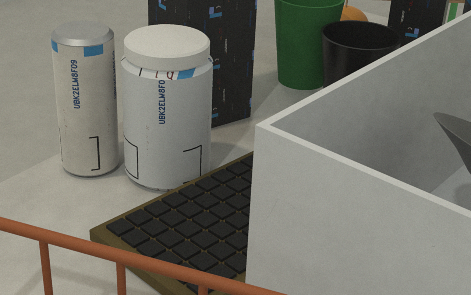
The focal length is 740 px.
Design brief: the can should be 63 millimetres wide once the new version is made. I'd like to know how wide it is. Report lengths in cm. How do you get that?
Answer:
Depth ≈ 64.7 cm
Edge pixels: (56, 100), (116, 97)
Size in pixels = √((116 - 56)² + (100 - 97)²) = 60 px
Physical size = depth × size in pixels / focal length = 64.7 × 60 / 740 = 5.2 cm
